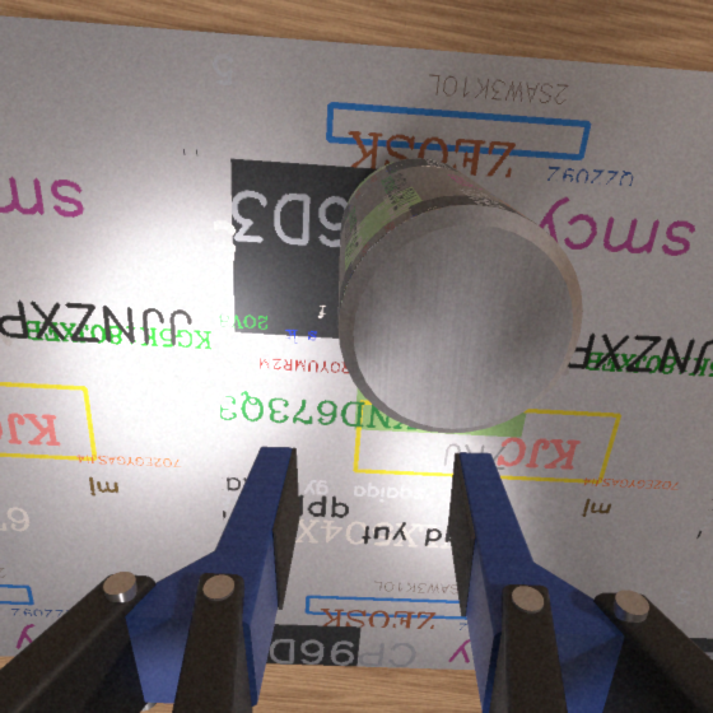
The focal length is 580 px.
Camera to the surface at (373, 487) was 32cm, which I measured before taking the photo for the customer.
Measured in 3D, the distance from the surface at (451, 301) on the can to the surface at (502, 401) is 3cm.
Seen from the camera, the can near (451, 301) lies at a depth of 15cm.
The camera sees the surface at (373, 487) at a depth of 32cm.
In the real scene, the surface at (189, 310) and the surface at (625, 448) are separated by 24cm, point to point.
